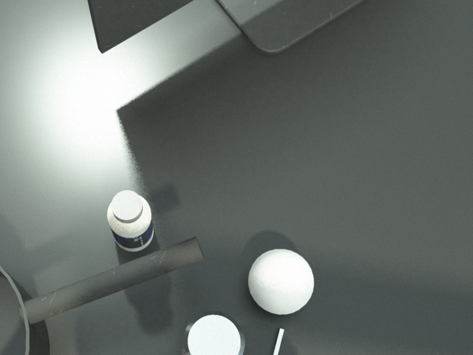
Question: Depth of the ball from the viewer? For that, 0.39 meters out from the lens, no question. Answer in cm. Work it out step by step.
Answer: Distance ≈ 39.0 cm (as stated)
No estimate is needed, so the answer is 39.0 cm.
